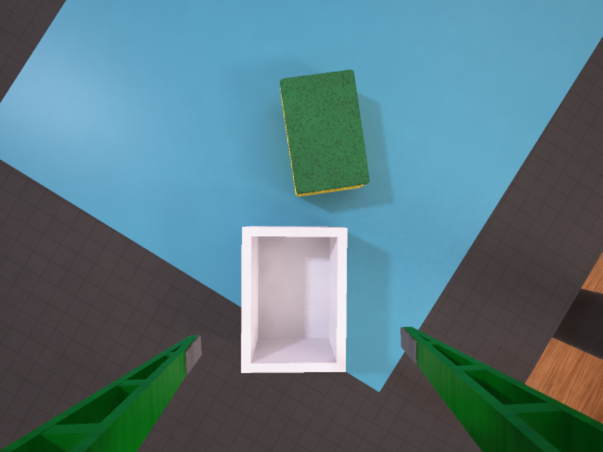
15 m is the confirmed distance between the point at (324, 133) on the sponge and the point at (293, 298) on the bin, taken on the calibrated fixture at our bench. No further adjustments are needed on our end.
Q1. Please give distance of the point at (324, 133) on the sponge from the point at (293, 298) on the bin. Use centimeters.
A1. 15 m can't be right. It looks like about 15.2 cm.

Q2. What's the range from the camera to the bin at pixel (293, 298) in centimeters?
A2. Approx. 26.5 cm.

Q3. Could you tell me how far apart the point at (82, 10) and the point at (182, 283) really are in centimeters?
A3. Approx. 26.7 cm.

